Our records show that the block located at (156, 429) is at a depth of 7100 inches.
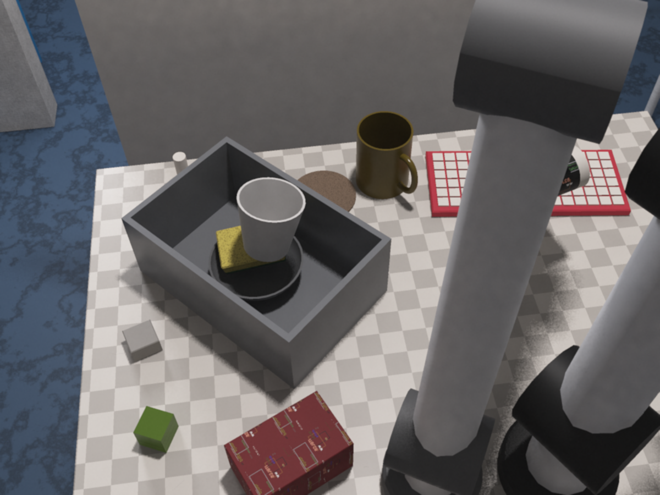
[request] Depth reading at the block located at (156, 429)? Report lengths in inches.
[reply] Roughly 35.7 inches. The 7100 inches figure must have the wrong number or unit.
